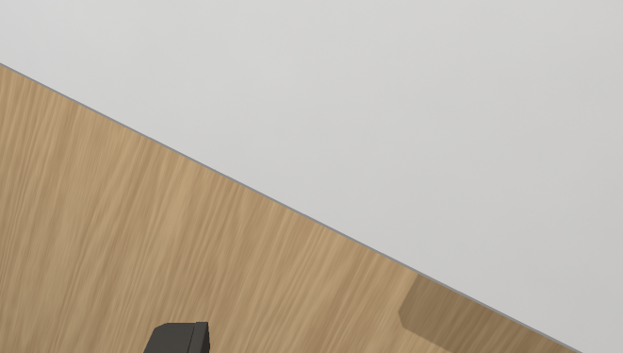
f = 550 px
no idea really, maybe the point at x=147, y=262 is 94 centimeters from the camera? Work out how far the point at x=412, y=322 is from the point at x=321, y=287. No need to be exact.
About 17 centimeters
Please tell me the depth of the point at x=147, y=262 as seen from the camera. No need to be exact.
About 108 centimeters
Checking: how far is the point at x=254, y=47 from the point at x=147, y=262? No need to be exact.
About 94 centimeters
